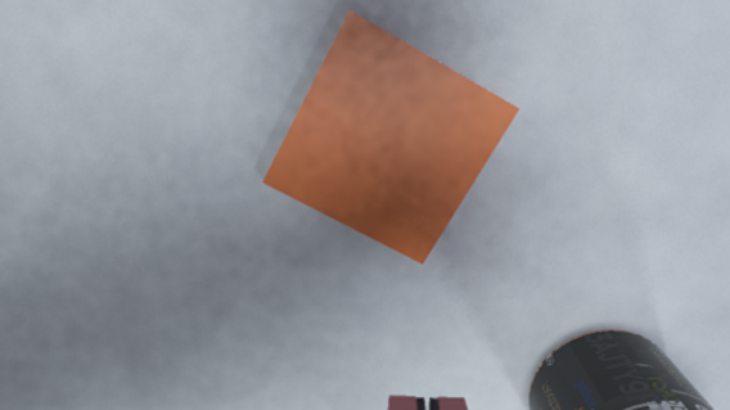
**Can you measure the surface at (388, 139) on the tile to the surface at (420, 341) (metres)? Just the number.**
0.104

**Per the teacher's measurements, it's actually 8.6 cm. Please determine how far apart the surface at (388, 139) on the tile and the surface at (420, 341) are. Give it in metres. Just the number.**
0.086

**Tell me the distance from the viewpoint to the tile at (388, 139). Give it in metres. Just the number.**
0.209

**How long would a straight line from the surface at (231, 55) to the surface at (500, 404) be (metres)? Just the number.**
0.178

